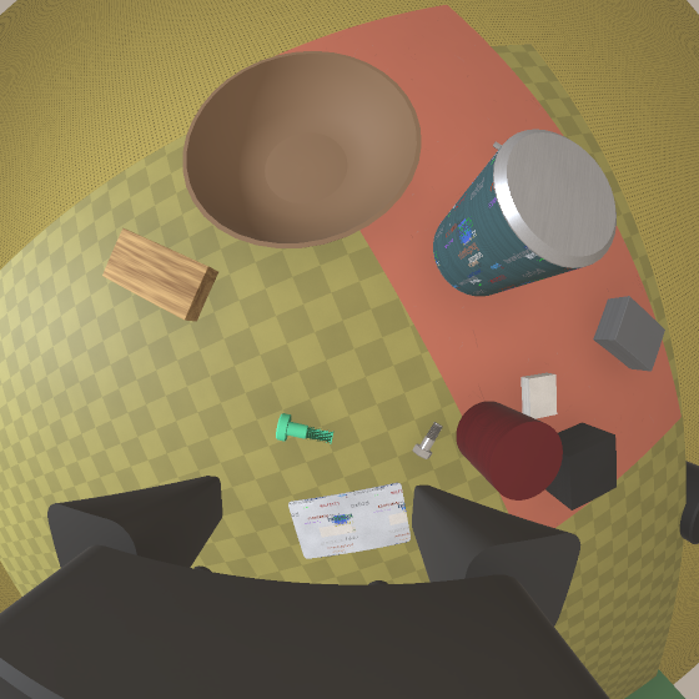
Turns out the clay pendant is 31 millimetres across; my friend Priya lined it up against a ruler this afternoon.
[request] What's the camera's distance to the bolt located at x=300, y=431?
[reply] Maybe 233 millimetres.
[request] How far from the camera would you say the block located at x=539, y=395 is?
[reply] Estimated at 233 millimetres.
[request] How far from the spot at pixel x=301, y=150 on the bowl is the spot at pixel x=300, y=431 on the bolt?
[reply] Estimated: 203 millimetres.
